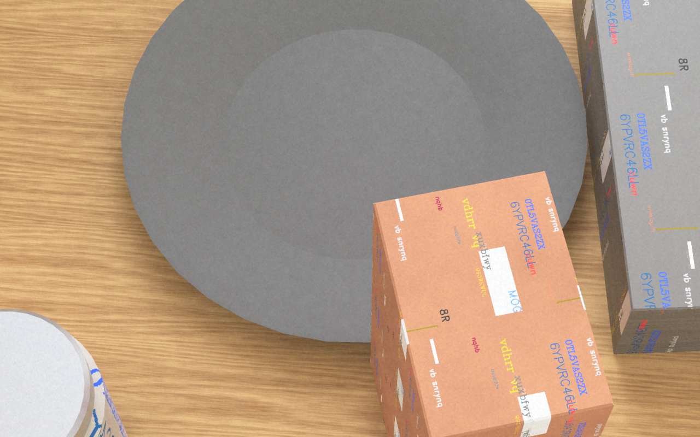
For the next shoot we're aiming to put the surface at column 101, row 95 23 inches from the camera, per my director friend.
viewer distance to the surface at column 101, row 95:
30.9 inches
